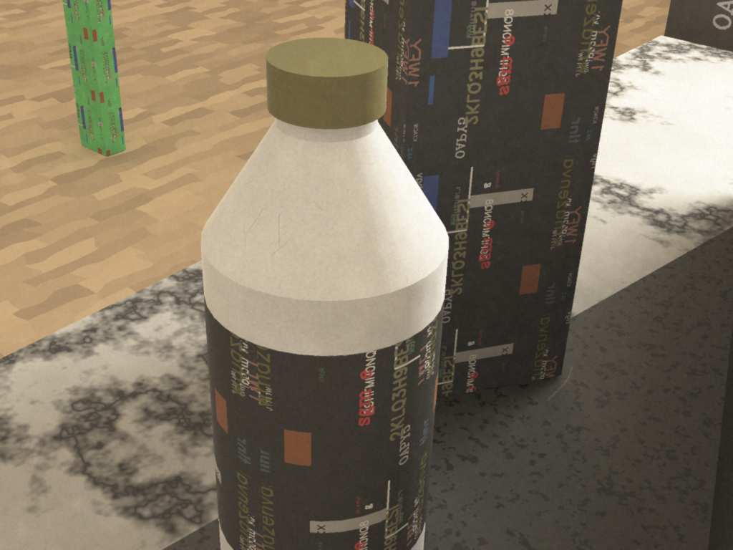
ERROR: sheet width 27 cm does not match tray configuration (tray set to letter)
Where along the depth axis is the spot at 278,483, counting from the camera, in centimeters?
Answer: Roughly 26.9 cm
